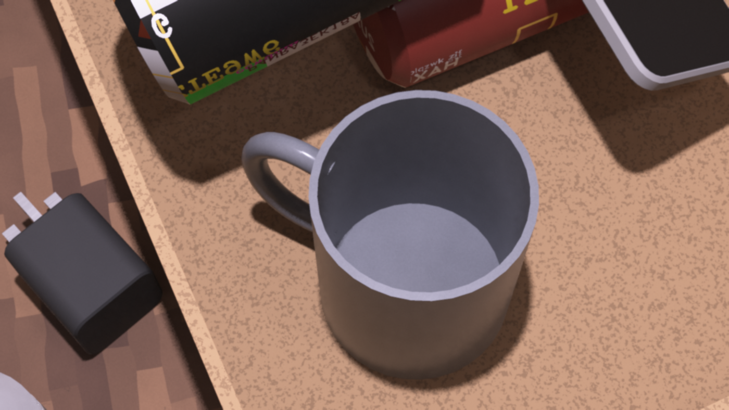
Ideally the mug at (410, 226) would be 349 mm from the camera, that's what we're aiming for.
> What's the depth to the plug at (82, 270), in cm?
It's 48.3 centimetres away.
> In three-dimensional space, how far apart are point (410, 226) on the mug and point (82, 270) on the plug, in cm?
Approximately 13.8 centimetres.
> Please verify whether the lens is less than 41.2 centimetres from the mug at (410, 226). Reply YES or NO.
NO
